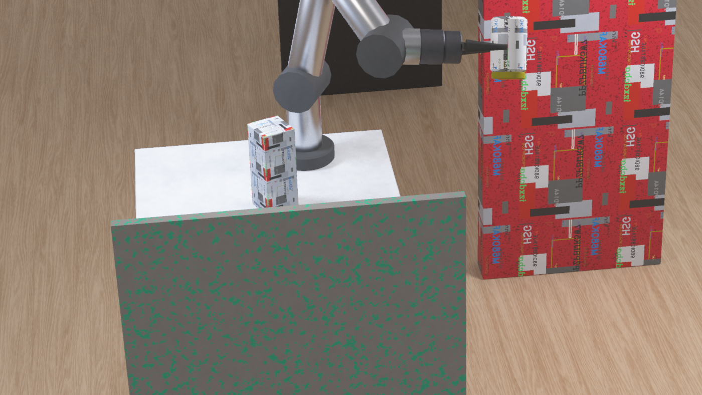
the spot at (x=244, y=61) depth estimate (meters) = 6.55
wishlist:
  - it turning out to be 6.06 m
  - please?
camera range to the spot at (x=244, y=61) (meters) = 6.55
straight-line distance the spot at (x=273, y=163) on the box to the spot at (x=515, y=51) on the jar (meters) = 0.57
